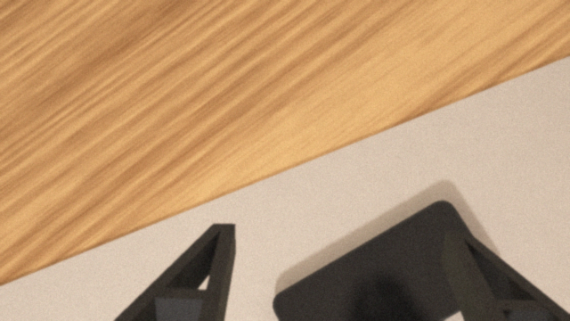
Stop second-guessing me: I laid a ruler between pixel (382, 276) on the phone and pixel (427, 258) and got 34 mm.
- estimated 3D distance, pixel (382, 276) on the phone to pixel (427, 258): 34 mm
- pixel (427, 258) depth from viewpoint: 401 mm
